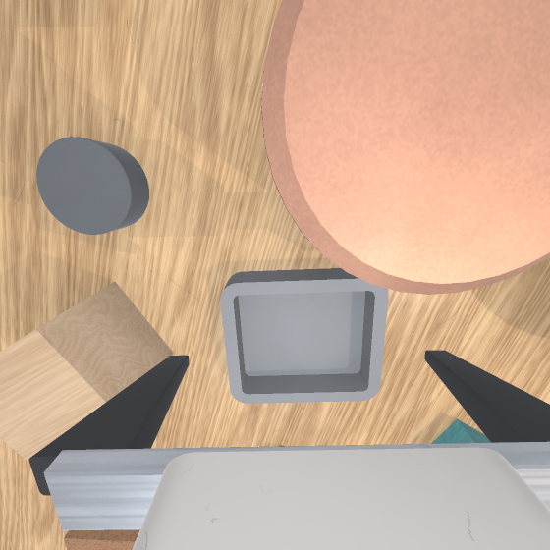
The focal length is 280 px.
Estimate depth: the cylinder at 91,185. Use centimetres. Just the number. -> 13.8
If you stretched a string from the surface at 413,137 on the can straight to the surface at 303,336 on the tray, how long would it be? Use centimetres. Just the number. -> 14.9
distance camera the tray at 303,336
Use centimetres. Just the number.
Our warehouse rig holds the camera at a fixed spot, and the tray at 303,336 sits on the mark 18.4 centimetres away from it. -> 18.4
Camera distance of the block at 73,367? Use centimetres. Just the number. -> 12.6
